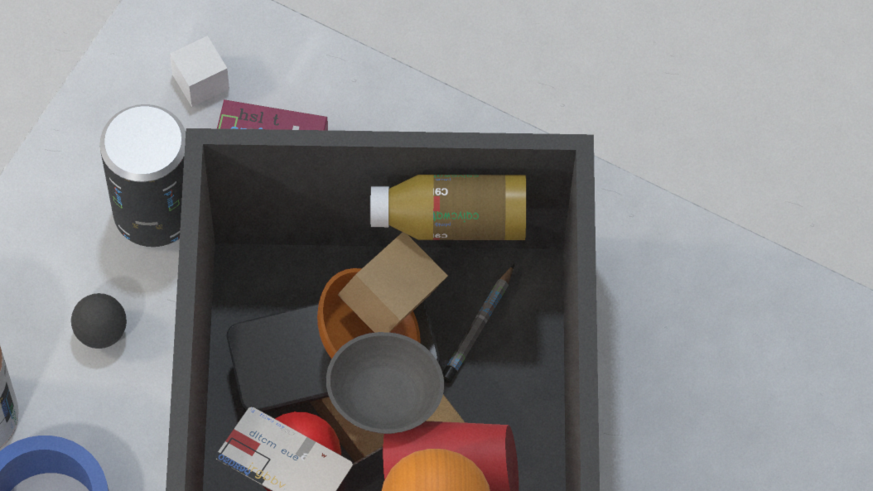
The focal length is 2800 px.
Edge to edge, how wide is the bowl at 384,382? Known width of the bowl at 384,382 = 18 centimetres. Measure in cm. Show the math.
True size = 18.0 cm (your figure)
No estimate is needed, so the answer is 18.0 cm.
